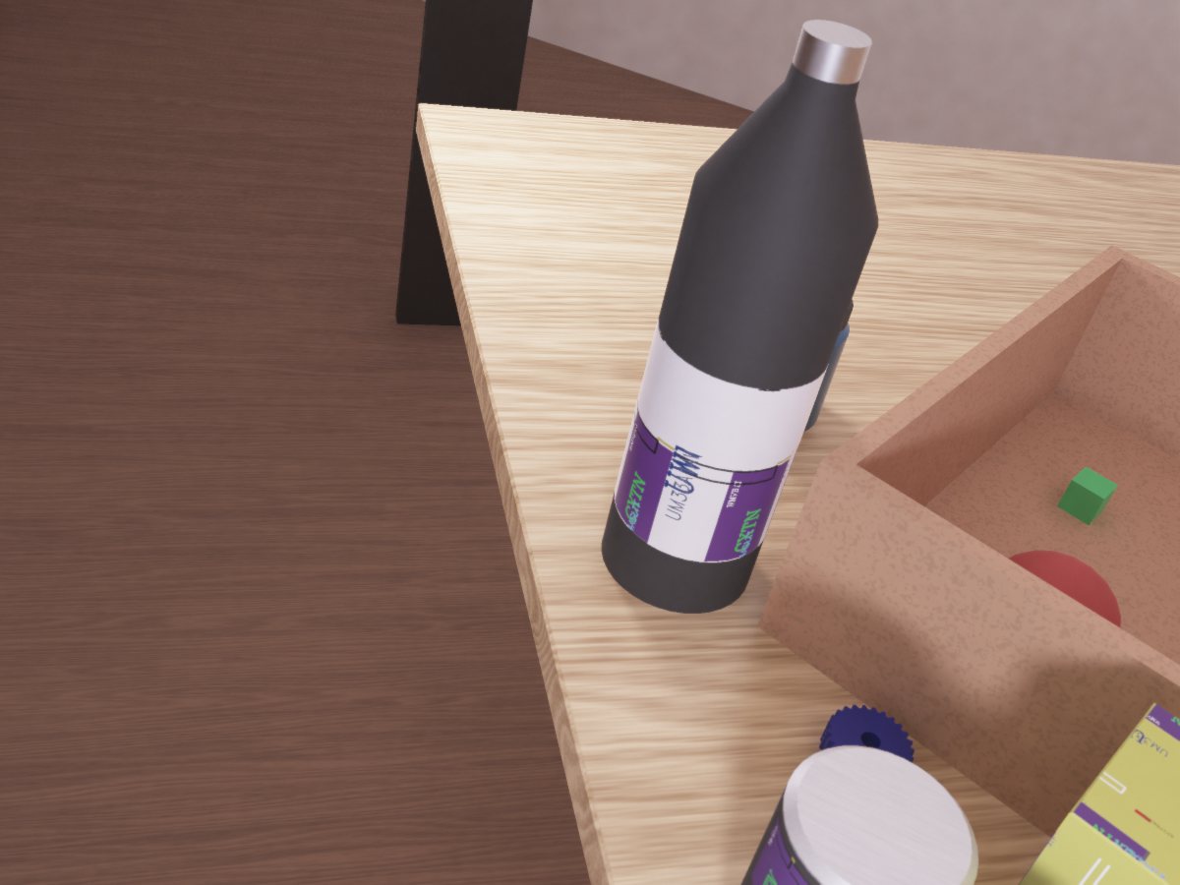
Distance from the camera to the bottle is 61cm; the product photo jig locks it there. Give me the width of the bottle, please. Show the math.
Depth = 61.0 cm (your figure)
Opposite edges: (667, 285), (834, 346)
Apparent span = √((834 − 667)² + (346 − 285)²) = 178 px
Focal length ≈ 1210 px
True span = depth × apparent span ÷ focal length = 61.0 × 178 ÷ 1210 = 9.0 cm
